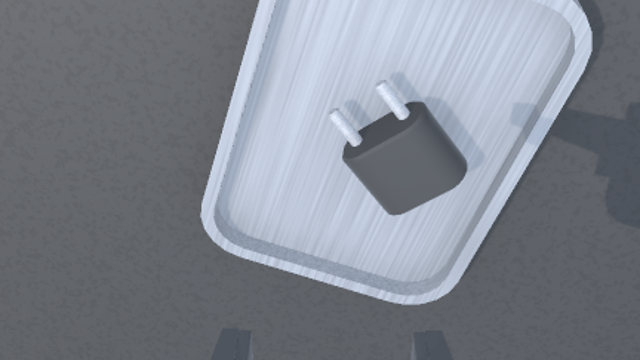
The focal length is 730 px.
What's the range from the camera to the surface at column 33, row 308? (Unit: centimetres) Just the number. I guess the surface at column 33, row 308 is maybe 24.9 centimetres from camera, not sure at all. 33.3
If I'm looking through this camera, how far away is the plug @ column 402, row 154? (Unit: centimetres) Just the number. 24
